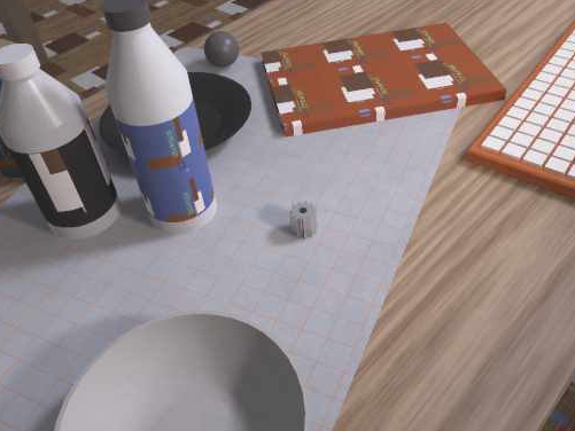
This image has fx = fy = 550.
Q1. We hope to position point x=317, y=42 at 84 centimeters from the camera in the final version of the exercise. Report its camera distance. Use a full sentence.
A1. The camera depth at point x=317, y=42 is 69.9 centimeters.

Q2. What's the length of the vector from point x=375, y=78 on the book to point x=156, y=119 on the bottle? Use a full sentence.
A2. The Euclidean distance from point x=375, y=78 on the book to point x=156, y=119 on the bottle measures 29.9 centimeters.

